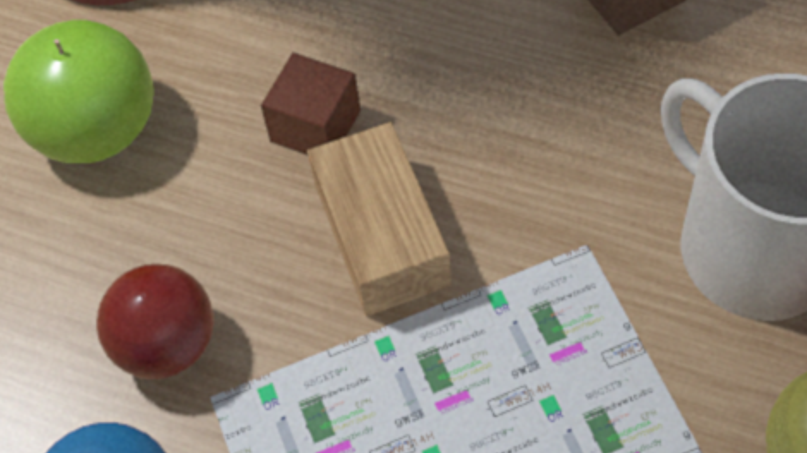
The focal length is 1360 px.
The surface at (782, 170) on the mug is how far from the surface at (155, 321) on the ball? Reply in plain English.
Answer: As the crow flies, the surface at (155, 321) on the ball to the surface at (782, 170) on the mug is 33.2 cm.
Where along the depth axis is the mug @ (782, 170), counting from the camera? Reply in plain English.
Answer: The range from the camera to the mug @ (782, 170) is 72.4 cm.
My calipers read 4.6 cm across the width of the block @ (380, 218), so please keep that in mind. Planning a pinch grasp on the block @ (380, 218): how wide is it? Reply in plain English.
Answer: The width of the block @ (380, 218) is 4.6 cm.
